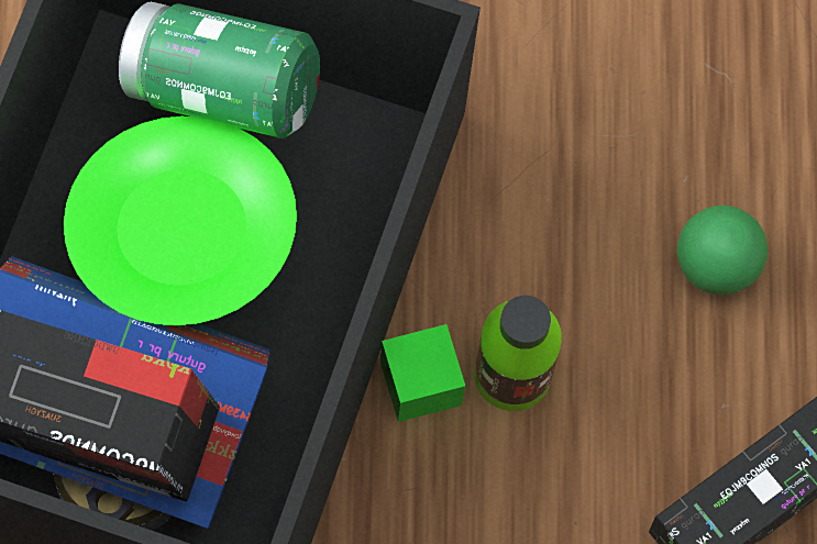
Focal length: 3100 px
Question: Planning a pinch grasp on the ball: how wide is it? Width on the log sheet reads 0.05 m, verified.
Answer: 0.05 m

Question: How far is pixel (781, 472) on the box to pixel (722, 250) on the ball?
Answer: Straight line: 0.13 m.

